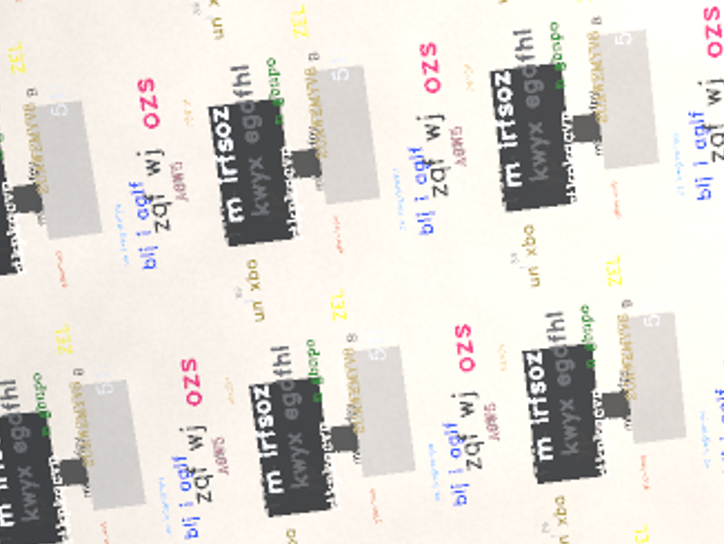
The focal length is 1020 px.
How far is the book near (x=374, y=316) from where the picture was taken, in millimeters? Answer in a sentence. The camera sees the book near (x=374, y=316) at a depth of 192 mm.
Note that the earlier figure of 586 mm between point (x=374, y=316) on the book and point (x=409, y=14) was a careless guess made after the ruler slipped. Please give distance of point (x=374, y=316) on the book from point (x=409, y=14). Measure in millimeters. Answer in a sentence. The 3D distance between point (x=374, y=316) on the book and point (x=409, y=14) comes to 55 mm.
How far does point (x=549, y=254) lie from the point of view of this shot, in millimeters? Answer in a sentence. Measured from the camera, point (x=549, y=254) is 189 mm away.
